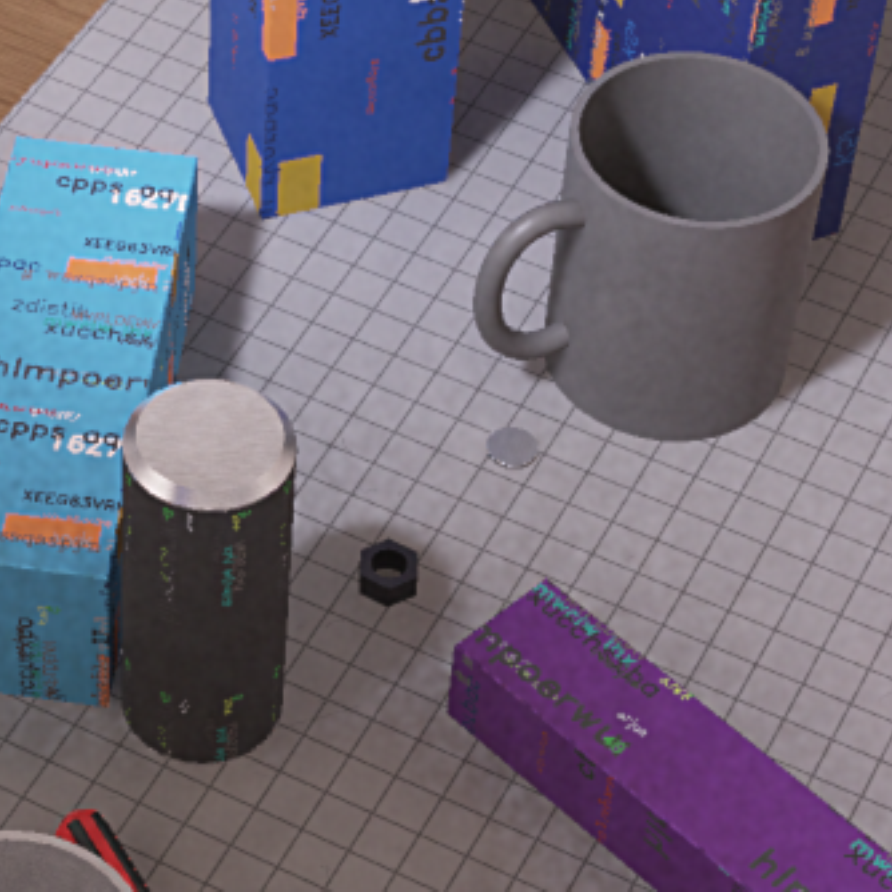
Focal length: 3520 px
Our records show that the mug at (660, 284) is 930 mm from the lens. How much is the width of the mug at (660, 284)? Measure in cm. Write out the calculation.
Distance from the camera = 93.0 cm (from the question)
Edges: (564, 175), (795, 313)
Size in the image = √((795 - 564)² + (313 - 175)²) = 269 px
True size = distance from the camera × size in the image / focal length = 93.0 × 269 / 3520 = 7.1 cm
